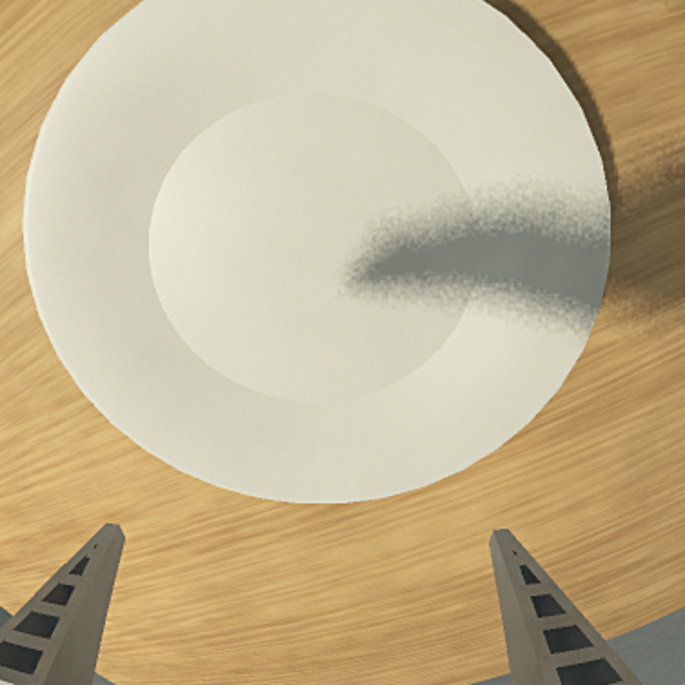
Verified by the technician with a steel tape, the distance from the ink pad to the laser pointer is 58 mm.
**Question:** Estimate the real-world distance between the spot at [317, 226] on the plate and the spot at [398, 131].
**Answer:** 48 mm

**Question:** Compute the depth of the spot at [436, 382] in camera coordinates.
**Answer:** 225 mm

